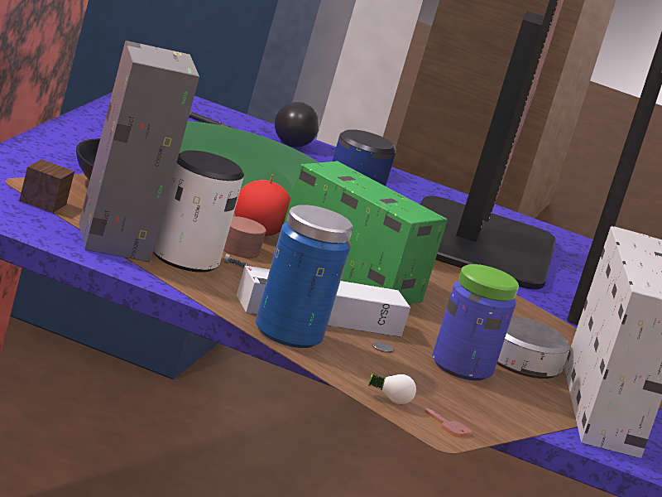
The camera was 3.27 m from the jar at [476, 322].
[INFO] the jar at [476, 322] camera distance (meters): 3.27
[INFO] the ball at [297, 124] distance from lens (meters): 4.09
